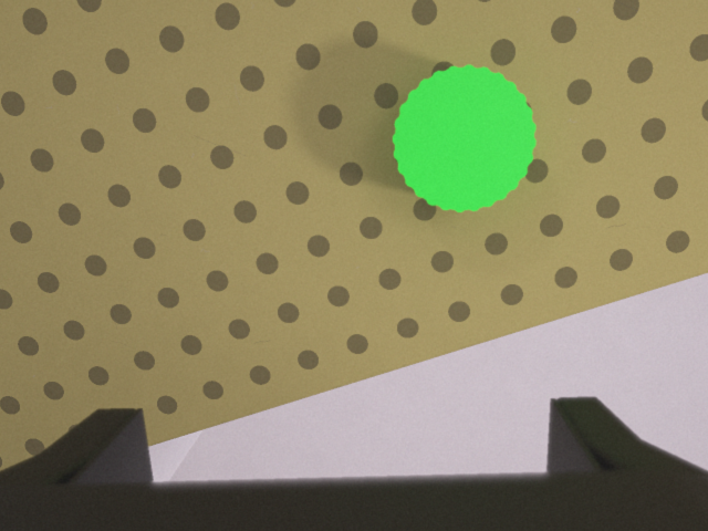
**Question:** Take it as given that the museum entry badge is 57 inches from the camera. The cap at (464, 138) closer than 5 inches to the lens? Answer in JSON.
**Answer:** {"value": false}

